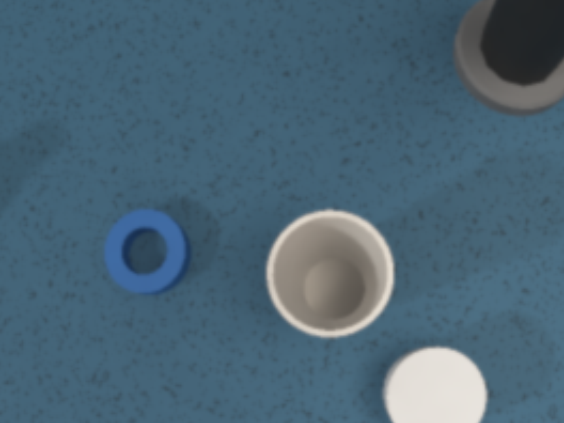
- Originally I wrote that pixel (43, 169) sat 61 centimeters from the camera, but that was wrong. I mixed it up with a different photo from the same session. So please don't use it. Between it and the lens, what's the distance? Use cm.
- Approx. 52.8 centimeters.
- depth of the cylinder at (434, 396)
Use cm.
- Approx. 42.9 centimeters.
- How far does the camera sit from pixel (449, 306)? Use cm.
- Approx. 48.4 centimeters.
